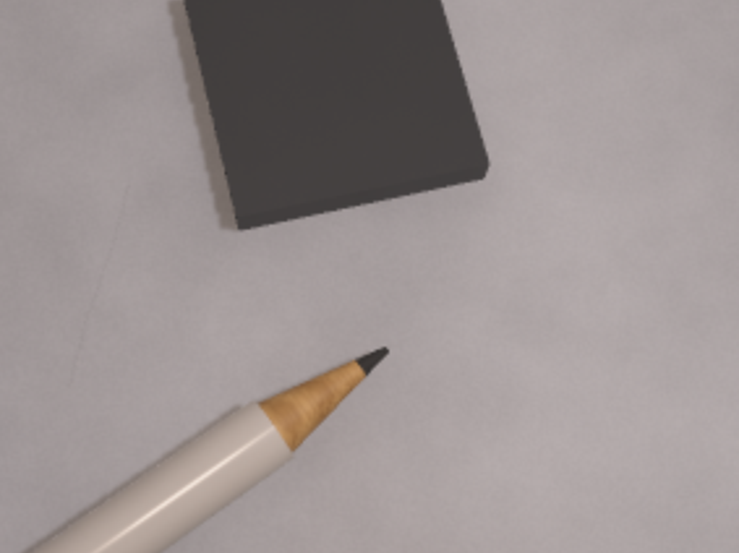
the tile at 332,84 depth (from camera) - 0.228 m
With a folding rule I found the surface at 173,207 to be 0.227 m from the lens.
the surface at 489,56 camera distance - 0.241 m
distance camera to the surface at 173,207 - 0.227 m
